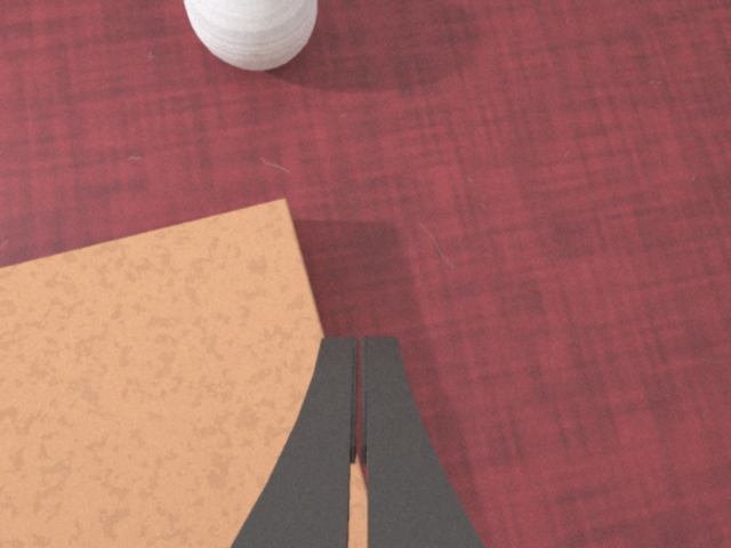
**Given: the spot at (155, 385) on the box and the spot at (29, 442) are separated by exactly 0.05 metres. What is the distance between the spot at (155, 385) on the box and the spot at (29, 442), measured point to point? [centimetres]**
5

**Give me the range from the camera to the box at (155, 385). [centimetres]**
20.6

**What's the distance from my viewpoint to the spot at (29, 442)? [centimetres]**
19.8

